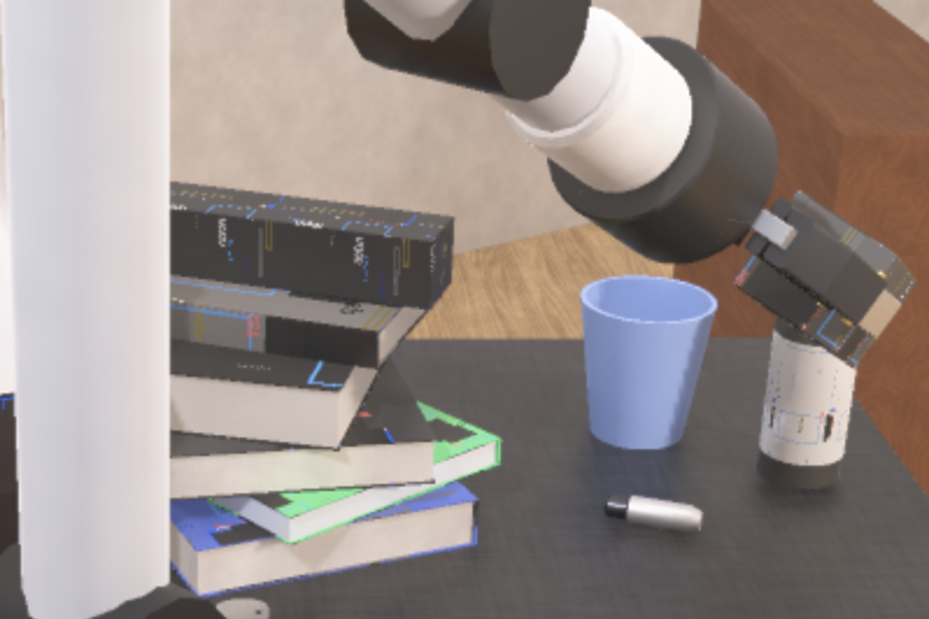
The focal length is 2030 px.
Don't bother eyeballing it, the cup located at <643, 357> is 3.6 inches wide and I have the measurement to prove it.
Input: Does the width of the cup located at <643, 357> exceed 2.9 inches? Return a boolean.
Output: true
